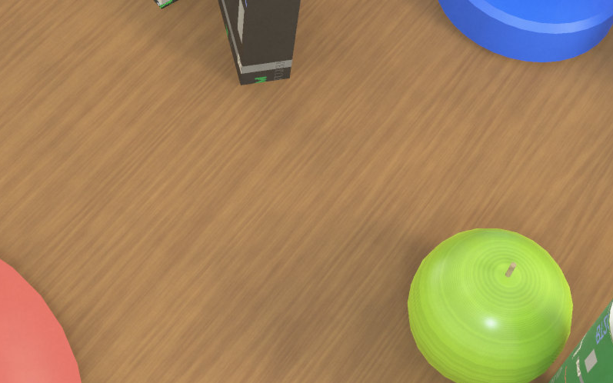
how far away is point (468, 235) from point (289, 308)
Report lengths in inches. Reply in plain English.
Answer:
Just about 4 inches.
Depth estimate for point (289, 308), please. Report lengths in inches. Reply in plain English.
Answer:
Roughly 22.4 inches.
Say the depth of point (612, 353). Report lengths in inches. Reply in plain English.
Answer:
The depth is 17.1 inches.
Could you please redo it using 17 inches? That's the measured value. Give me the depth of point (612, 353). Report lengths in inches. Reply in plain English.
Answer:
It's 17 inches, as stated.
